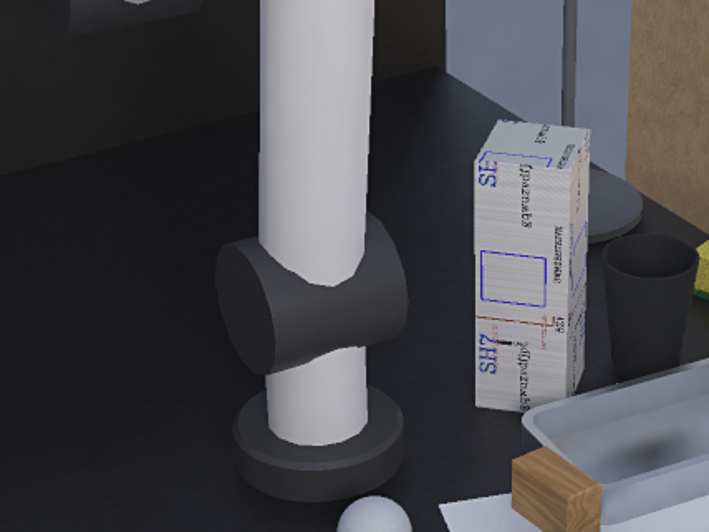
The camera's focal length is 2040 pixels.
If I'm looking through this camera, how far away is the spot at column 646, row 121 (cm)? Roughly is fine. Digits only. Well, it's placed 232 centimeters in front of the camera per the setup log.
232
